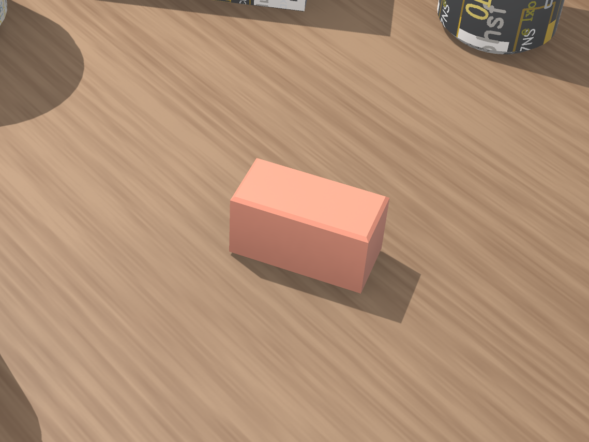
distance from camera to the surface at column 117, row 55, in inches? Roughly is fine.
Approx. 21 inches
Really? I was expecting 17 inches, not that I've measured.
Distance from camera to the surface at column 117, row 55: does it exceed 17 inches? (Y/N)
Y
